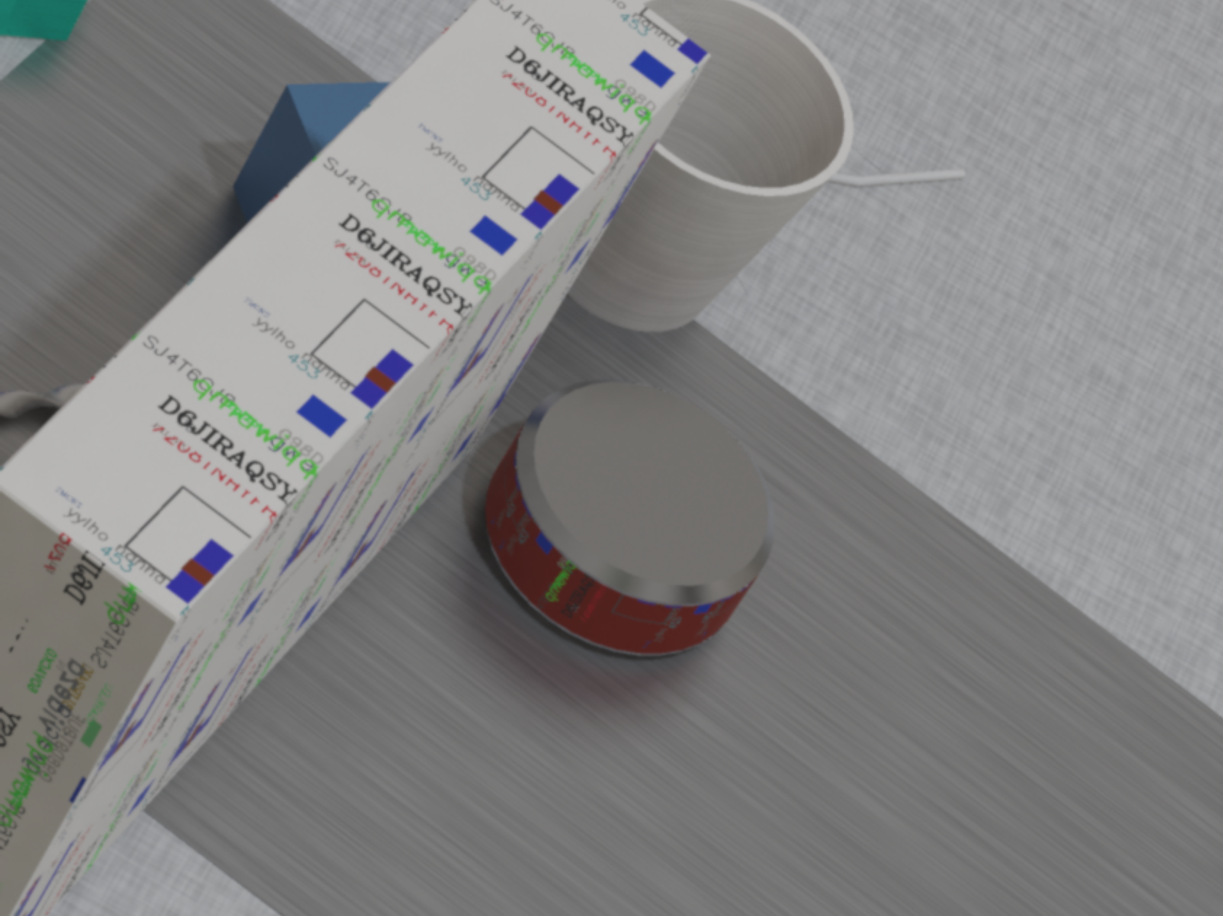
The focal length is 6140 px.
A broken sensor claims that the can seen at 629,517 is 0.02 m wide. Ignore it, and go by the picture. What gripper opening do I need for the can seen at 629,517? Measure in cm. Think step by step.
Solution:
Distance from the camera ≈ 185.6 cm
Endpoints: (514, 441), (743, 594)
Apparent span = sqrt((743 - 514)^2 + (594 - 441)^2) = 275 px
True span = distance from the camera * apparent span / focal length = 185.6 * 275 / 6140 = 8.3 cm
